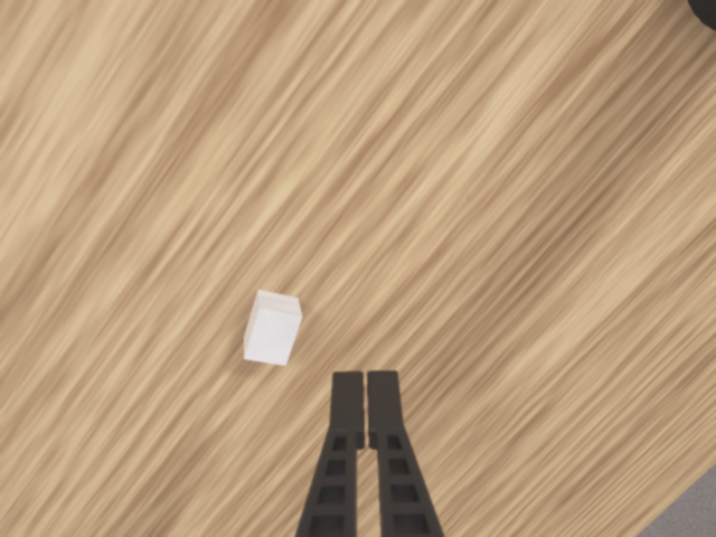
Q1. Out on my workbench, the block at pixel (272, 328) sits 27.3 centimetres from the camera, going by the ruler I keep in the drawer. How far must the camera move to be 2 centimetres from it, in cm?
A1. It works out to 25.3 centimetres.

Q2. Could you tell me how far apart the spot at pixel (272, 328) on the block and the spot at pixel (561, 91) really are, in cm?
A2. 22.5 centimetres

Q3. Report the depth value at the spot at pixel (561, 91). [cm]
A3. The depth is 28.4 centimetres.

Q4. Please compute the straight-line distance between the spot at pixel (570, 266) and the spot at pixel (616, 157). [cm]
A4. Straight line: 8 centimetres.

